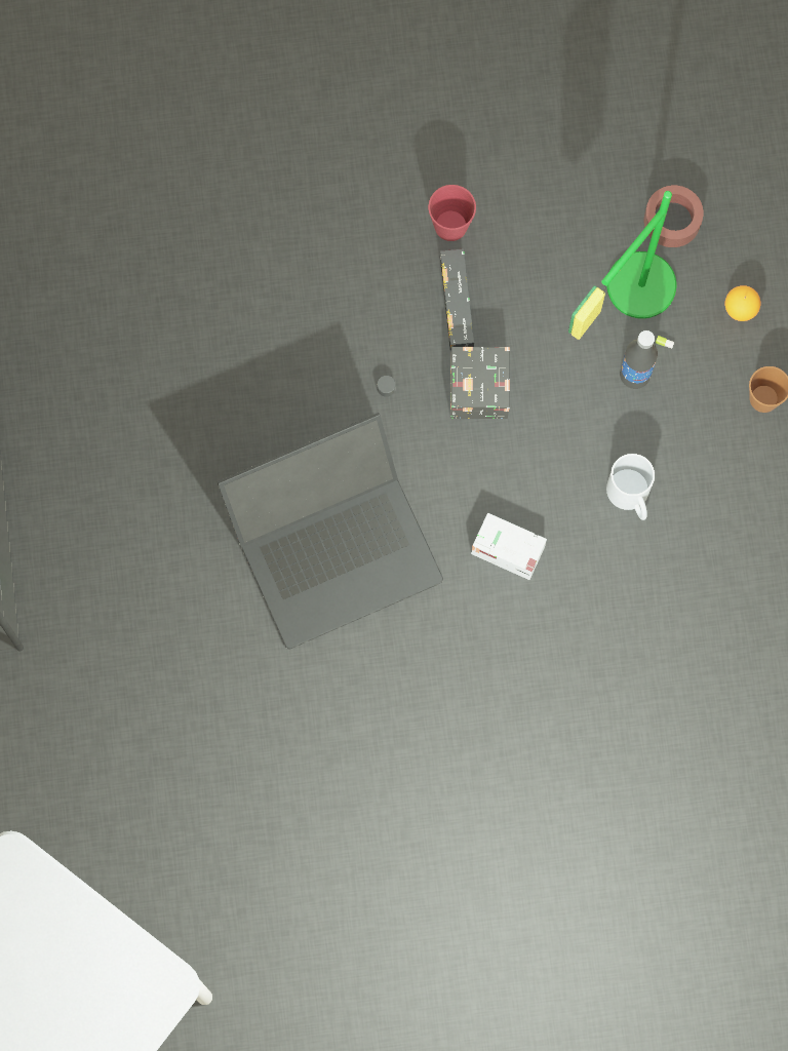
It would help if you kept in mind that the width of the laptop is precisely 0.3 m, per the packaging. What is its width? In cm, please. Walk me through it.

Actual span ≈ 30.0 cm (from the question)
So the width is 30.0 cm.
